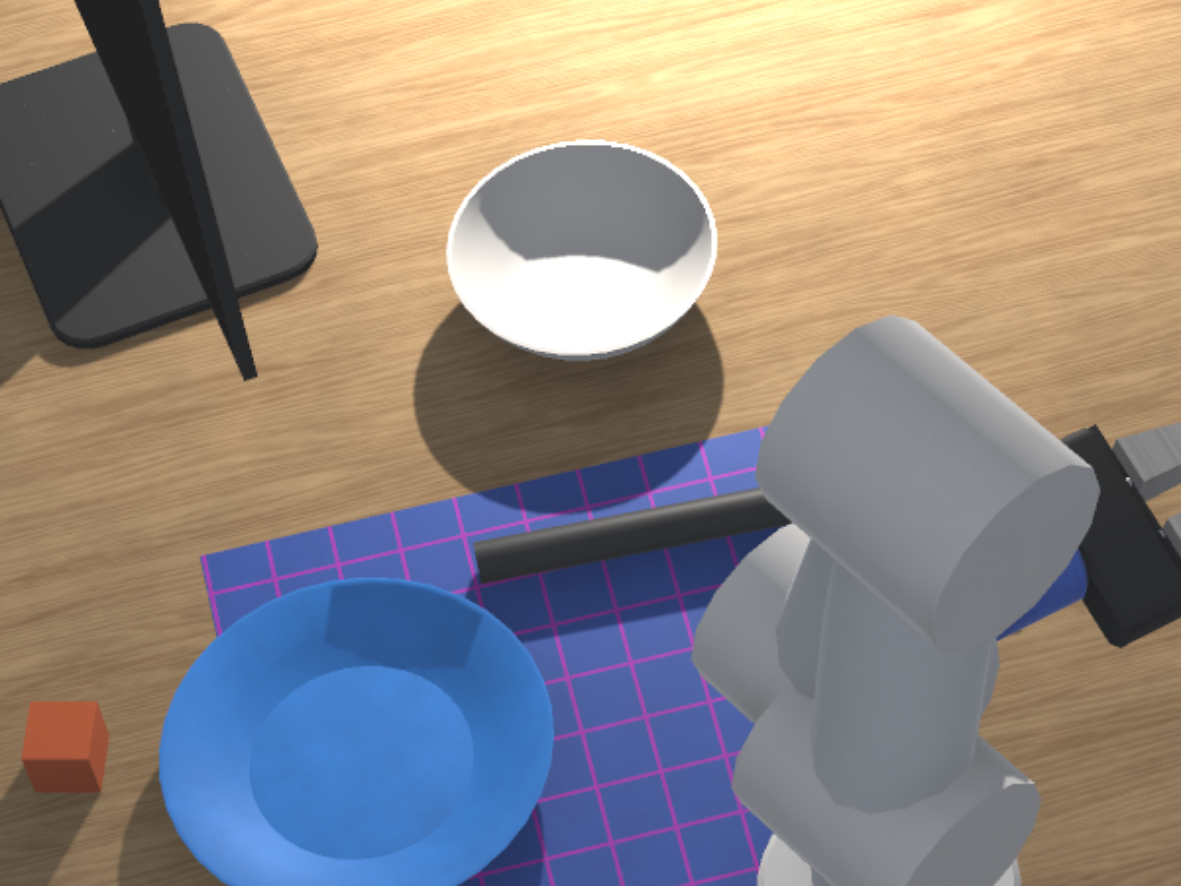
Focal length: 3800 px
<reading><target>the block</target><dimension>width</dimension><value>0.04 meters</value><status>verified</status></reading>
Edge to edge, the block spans 0.04 meters.
